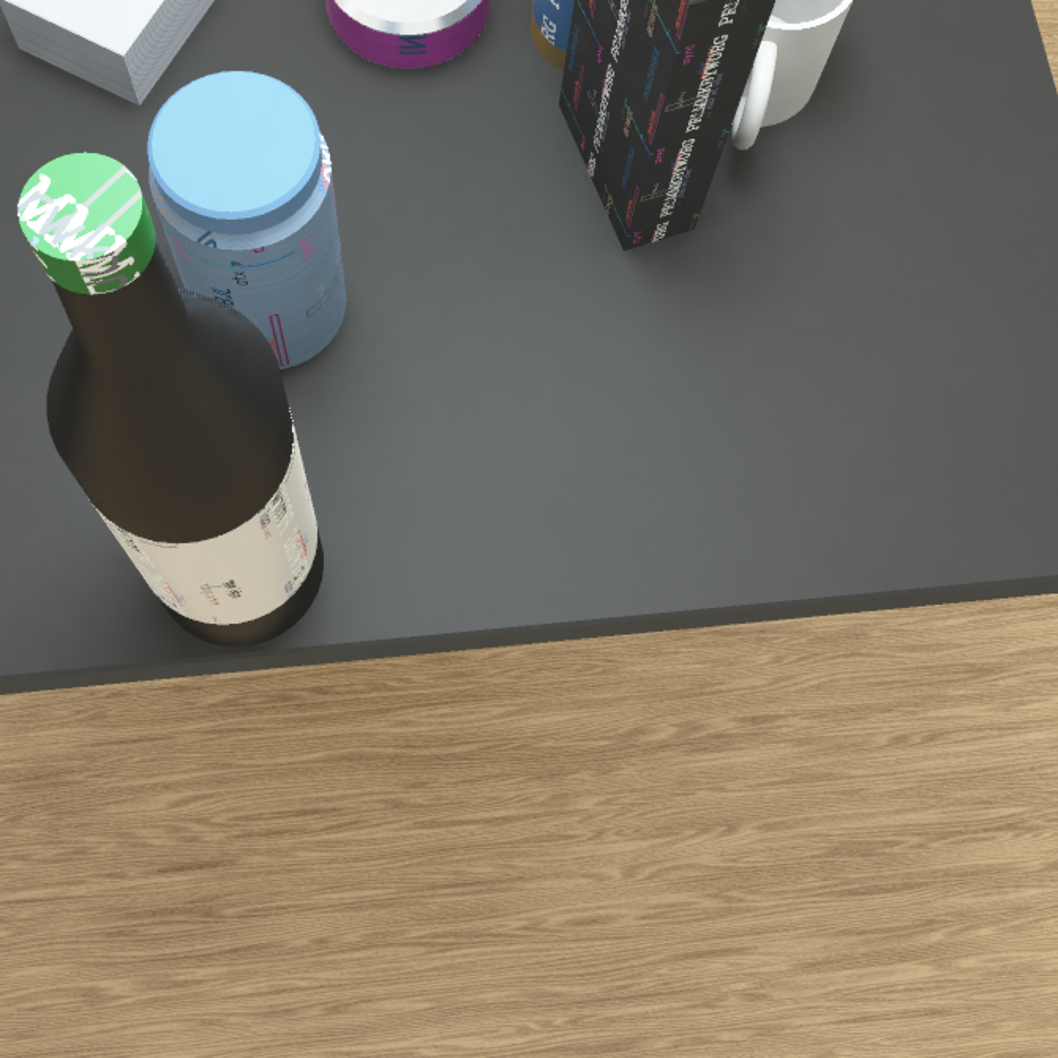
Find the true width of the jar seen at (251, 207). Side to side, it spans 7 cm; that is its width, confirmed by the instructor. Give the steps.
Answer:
Actual size: about 7.0 cm (your figure)
There's nothing to calculate: the width is 7.0 cm.
